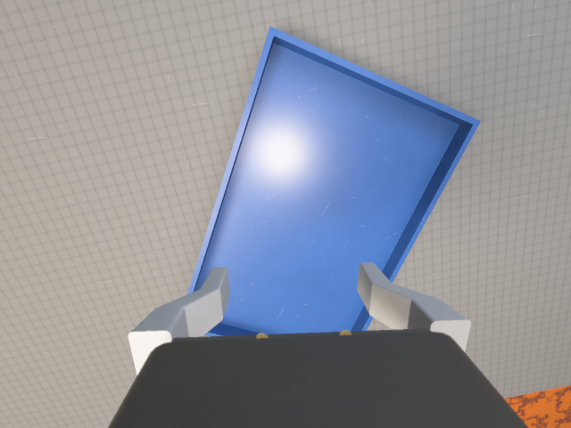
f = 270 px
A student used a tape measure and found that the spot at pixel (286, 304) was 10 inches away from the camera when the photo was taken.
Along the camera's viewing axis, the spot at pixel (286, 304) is 10 inches out.
